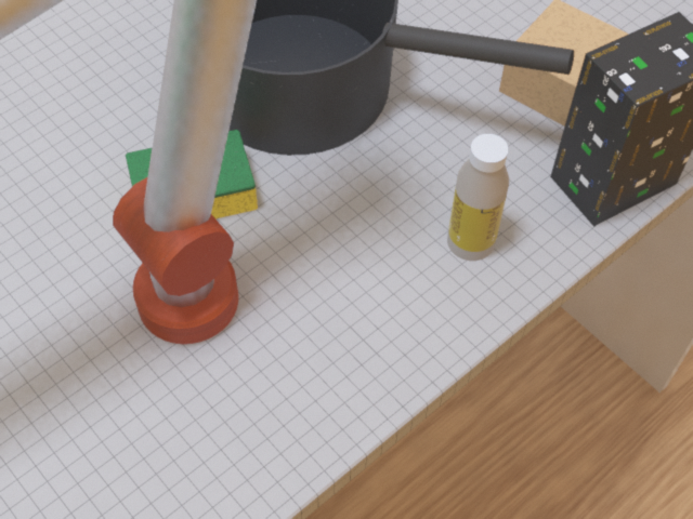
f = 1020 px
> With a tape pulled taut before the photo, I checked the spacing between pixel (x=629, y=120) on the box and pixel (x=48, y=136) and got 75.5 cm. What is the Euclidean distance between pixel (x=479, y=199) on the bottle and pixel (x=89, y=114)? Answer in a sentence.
I get 56.9 cm.
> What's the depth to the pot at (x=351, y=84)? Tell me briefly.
127.6 cm from the camera.
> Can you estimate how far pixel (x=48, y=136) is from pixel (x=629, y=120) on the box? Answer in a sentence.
It comes to 75.5 cm.
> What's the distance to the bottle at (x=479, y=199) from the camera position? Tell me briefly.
116.3 cm.
